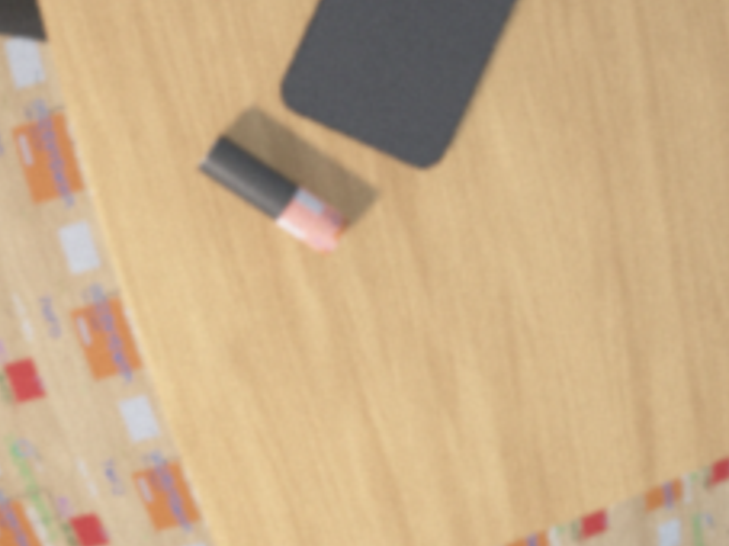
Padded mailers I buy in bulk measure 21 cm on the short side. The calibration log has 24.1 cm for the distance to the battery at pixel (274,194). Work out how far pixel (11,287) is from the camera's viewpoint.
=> 89.6 cm
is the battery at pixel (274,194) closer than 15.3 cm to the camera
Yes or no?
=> No
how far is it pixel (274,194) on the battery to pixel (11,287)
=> 76.7 cm
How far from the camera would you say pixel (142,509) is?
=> 99.4 cm
